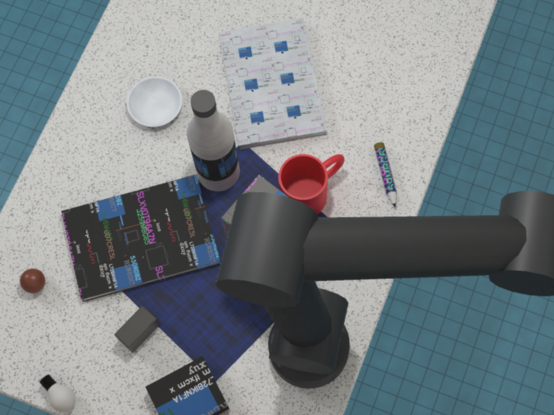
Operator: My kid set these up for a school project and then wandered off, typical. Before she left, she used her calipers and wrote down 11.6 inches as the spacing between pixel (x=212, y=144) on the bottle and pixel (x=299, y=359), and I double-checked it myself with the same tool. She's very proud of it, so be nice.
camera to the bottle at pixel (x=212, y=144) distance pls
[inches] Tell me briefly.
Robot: 51.9 inches from the camera.
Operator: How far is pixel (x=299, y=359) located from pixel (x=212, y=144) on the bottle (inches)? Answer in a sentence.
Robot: I get 11.6 inches.
